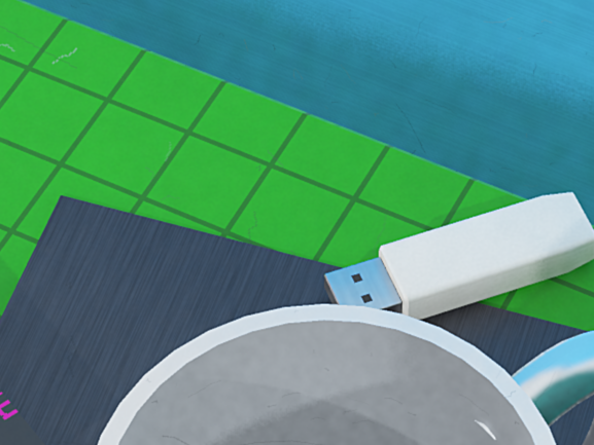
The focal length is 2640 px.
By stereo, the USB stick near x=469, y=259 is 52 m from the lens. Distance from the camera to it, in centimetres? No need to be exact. I think there's been a mix-up: it looks like 52 cm, not 52 m.
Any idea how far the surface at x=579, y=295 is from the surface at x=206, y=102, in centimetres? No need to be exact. The distance is about 9 cm.
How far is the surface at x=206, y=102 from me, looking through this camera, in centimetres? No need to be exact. Somewhere near 56 cm.
